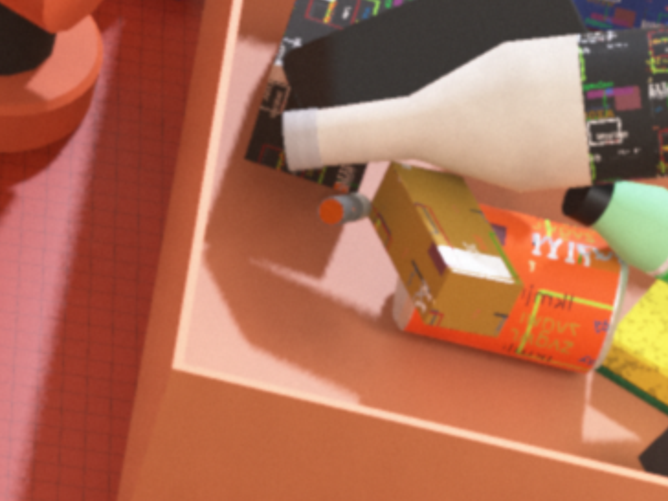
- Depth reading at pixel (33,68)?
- Looks like 1.78 m.
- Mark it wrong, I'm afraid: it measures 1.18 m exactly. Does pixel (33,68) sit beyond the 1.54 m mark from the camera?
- no
